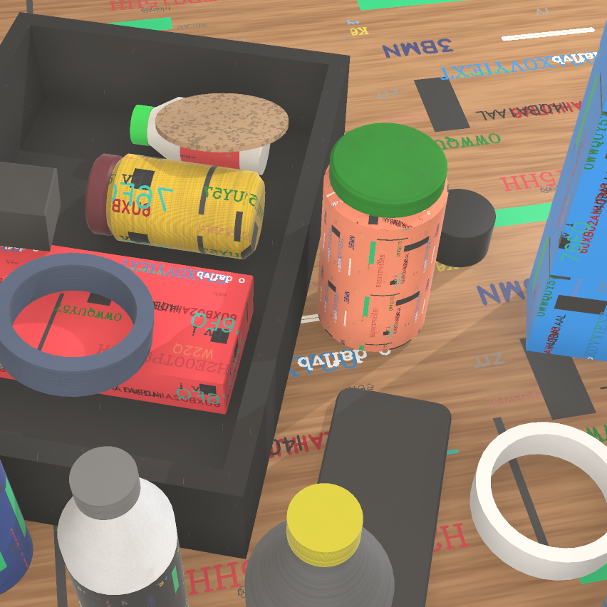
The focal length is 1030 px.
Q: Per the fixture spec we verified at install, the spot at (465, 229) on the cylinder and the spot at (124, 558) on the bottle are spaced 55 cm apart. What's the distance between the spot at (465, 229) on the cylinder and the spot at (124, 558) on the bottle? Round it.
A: 55 cm
